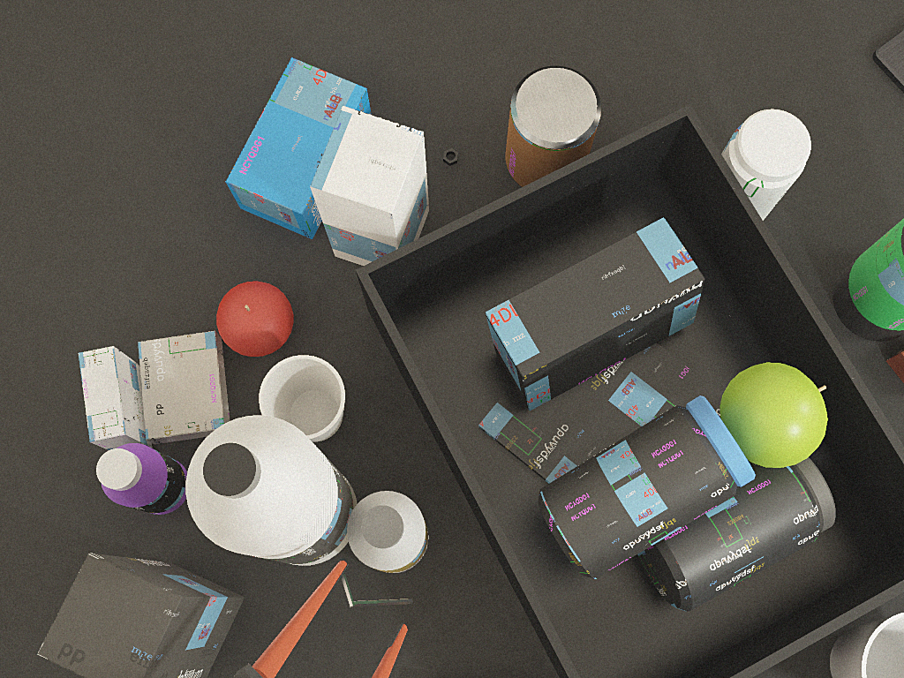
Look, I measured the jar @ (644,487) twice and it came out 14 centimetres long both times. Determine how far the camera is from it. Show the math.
True size = 14.0 cm (your figure)
Edge pixels: (556, 540), (730, 435)
Apparent size = √((730 − 556)² + (540 − 435)²) = 203 px
Focal length ≈ 1070 px
Distance from the camera = focal length × true size ÷ apparent size = 1070 × 14.0 ÷ 203 = 73.8 cm
